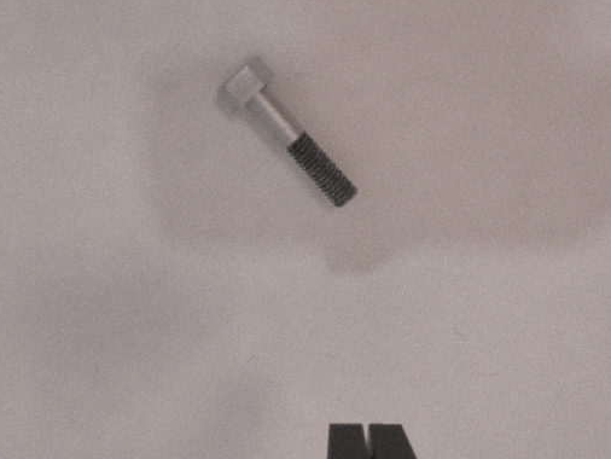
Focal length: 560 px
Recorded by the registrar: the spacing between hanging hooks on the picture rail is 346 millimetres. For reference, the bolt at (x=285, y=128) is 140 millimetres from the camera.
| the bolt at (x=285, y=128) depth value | 140 millimetres. |
